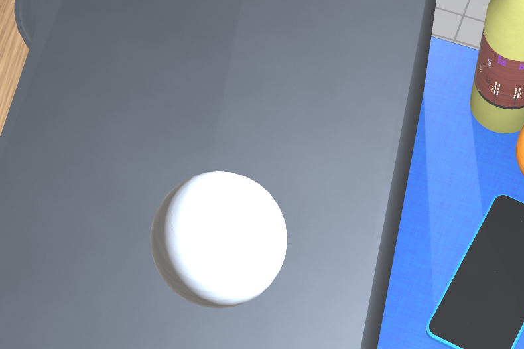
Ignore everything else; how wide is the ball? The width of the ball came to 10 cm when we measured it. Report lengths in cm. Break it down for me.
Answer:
Actual size = 10.0 cm (from the question)
Answer: 10.0 cm
